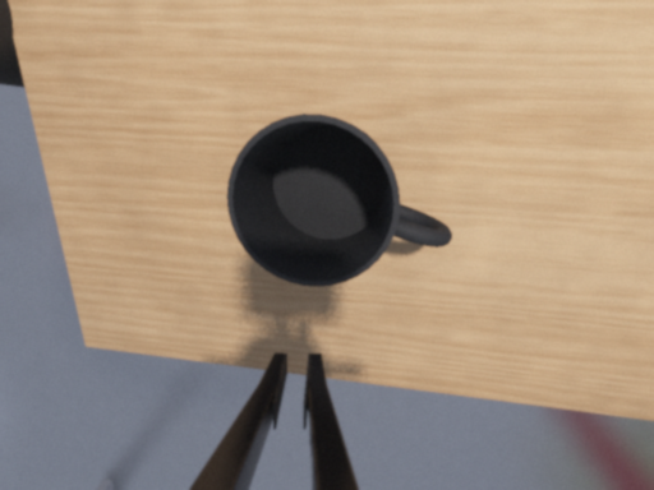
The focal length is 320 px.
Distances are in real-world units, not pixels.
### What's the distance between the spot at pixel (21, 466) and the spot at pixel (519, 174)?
2517 millimeters

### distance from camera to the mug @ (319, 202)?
232 millimeters

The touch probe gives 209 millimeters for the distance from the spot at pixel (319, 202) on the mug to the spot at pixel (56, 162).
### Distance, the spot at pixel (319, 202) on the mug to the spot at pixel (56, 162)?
209 millimeters

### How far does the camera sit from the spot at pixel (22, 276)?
1253 millimeters

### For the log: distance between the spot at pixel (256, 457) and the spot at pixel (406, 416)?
1353 millimeters

